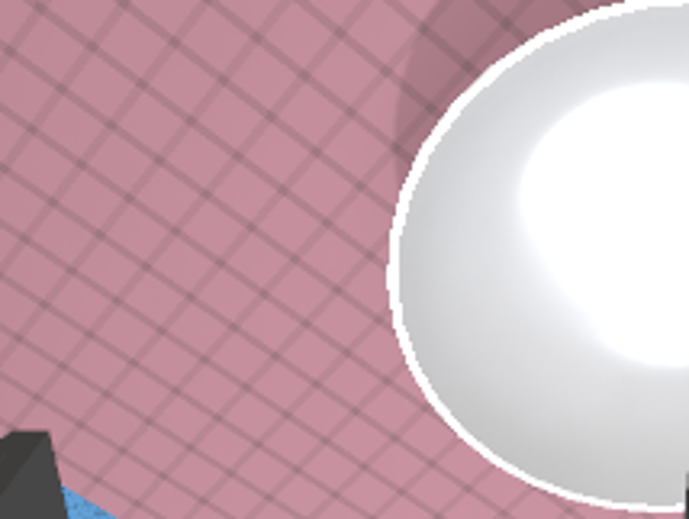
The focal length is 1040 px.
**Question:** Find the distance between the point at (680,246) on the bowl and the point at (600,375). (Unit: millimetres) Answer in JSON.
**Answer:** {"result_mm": 60}

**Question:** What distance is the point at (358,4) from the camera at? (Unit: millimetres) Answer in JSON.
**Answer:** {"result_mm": 353}

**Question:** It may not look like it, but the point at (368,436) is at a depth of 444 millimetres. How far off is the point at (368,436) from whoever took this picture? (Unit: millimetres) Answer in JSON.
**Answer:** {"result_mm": 444}

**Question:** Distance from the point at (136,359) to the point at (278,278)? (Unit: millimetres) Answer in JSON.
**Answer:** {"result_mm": 72}

